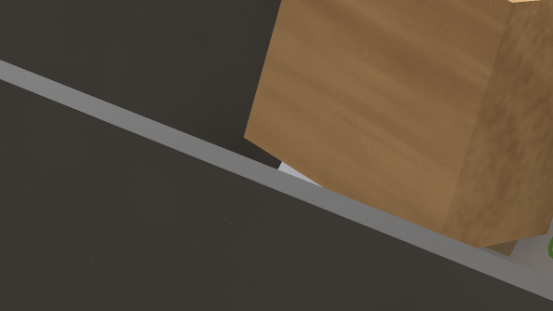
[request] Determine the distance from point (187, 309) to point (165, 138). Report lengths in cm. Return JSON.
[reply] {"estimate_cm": 4.7}
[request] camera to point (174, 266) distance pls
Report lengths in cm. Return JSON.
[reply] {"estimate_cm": 65.8}
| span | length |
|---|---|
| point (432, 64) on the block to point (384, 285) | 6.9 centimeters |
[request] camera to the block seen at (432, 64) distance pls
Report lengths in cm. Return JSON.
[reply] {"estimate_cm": 65.2}
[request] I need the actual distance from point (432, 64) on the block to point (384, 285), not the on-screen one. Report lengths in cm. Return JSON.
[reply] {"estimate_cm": 6.9}
